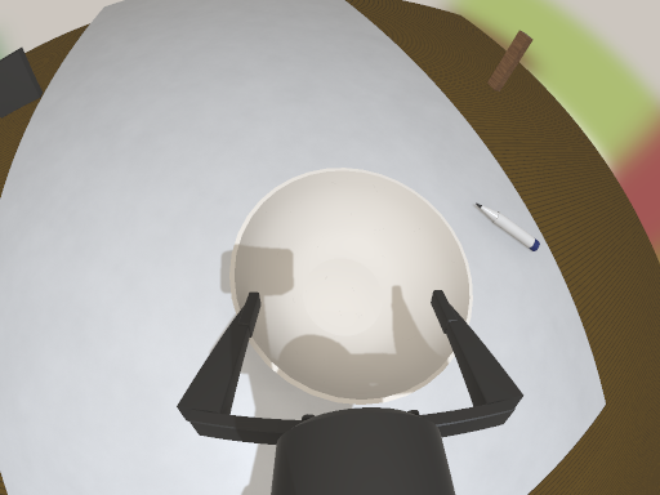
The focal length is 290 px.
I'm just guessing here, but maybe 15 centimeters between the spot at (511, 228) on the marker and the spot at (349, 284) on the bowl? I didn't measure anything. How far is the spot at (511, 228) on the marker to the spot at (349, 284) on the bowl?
21 centimeters.
